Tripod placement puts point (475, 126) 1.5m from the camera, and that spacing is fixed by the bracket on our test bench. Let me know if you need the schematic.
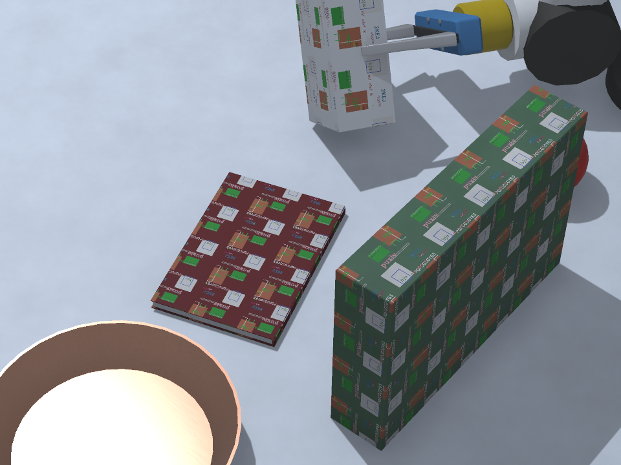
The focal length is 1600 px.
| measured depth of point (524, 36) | 1.5m |
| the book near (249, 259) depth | 1.4m |
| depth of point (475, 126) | 1.5m |
